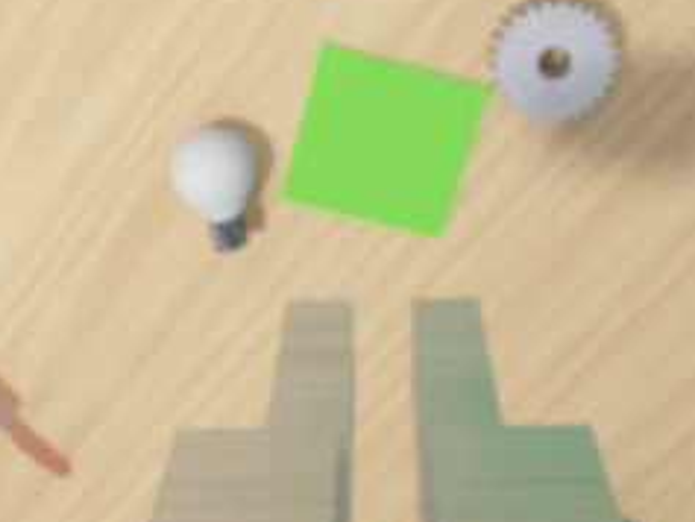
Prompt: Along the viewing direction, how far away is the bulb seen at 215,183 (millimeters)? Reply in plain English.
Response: Around 274 mm.

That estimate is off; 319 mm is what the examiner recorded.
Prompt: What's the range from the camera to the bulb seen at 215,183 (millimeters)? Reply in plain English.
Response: Depth: 319 mm.

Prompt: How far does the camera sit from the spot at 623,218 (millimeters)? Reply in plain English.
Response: That's 354 mm.

